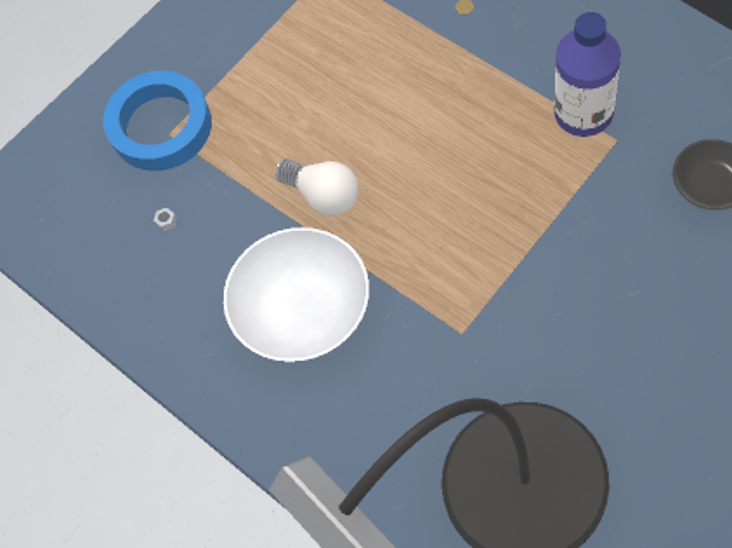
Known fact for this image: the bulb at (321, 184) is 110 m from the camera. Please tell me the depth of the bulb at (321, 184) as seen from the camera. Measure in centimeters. About 109.7cm, going by the photo. Is 110 m a typo?
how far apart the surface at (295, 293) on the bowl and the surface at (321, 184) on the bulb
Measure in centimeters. 11.2cm
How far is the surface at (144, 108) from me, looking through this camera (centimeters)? 123.3cm
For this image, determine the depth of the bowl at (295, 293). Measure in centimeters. 110.4cm
